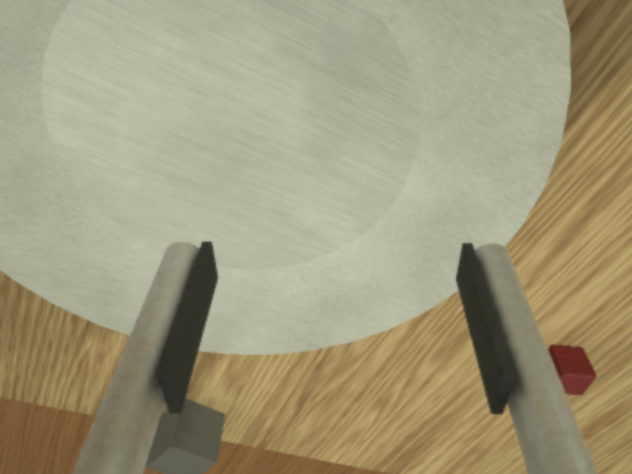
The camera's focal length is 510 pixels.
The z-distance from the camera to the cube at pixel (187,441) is 31.8 centimetres.
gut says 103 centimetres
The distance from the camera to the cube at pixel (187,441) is 31.8 centimetres.
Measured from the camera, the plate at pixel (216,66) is 18.3 centimetres away.
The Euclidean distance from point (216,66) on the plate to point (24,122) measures 7.9 centimetres.
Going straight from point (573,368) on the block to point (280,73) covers 23.1 centimetres.
